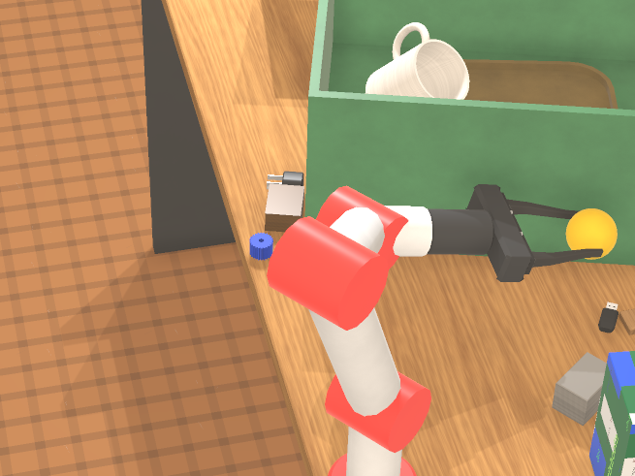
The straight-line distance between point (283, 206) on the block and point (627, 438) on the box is 1.8 ft.
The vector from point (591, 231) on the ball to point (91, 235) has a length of 4 ft.
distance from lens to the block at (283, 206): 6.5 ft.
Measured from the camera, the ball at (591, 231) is 6.1 ft away.
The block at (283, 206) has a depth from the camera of 6.5 ft.
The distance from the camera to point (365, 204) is 5.8 ft.
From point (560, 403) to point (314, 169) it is 1.2 ft.
